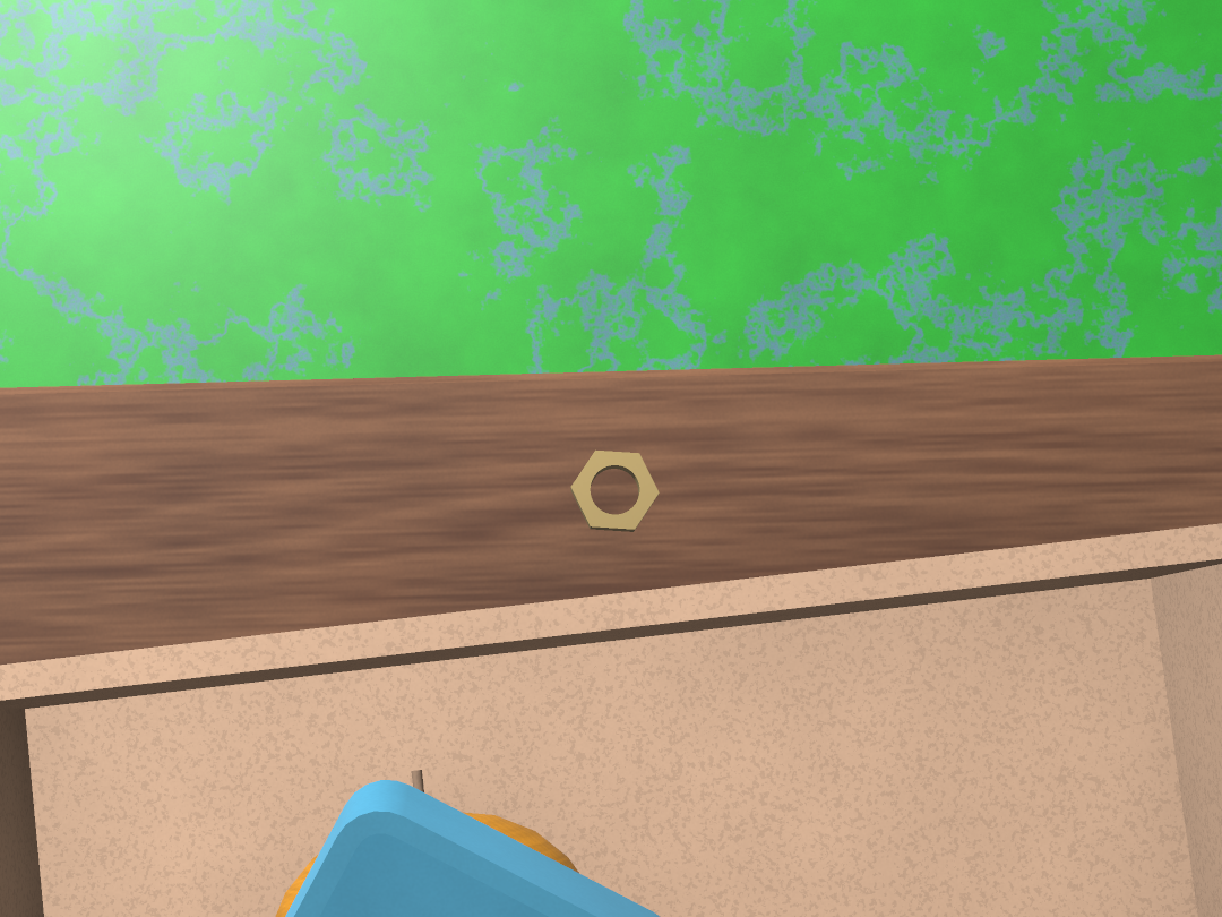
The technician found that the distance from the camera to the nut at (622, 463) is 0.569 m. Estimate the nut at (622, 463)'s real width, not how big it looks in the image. About 0.016 m
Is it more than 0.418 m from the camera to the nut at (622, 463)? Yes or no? Yes
